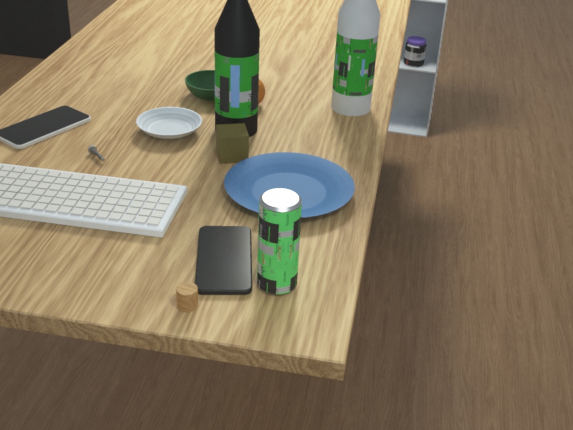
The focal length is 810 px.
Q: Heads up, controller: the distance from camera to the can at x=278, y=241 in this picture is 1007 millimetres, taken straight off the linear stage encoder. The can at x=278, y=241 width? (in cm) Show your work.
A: Distance ≈ 100.7 cm, as given
Edge pixels: (258, 240), (299, 242)
Apparent size = √((299 − 258)² + (242 − 240)²) = 41 px
True size = distance × apparent size / focal length = 100.7 × 41 / 810 = 5.1 cm
